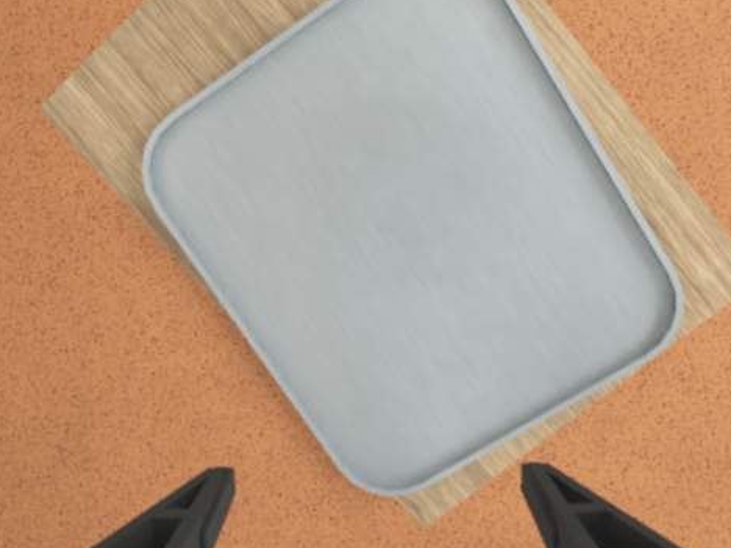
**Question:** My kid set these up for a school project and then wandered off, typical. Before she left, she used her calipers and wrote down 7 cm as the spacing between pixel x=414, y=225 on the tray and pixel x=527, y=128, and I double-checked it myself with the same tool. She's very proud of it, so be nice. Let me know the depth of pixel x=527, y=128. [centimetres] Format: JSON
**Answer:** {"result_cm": 29.9}

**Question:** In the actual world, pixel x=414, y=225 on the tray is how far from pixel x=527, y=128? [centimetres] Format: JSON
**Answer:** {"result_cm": 7}

